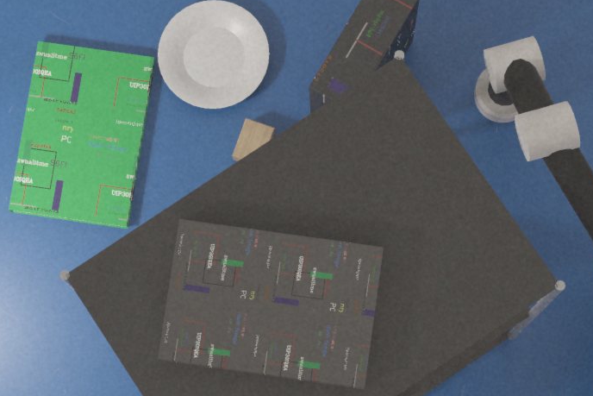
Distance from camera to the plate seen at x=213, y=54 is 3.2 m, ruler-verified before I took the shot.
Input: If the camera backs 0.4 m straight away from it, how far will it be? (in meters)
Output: 3.6 m.
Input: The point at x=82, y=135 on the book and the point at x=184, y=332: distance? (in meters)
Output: 0.8 m.
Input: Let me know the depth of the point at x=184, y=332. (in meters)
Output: 2.4 m.
